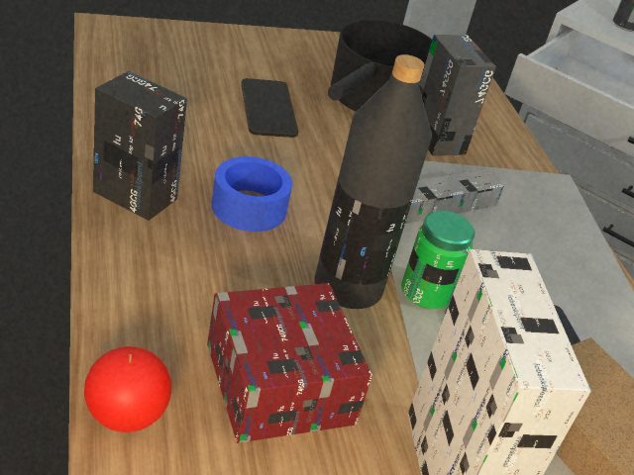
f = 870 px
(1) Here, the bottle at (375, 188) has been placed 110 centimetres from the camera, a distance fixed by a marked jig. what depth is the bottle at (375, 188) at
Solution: 110 centimetres
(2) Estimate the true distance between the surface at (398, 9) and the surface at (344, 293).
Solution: About 289.6 centimetres
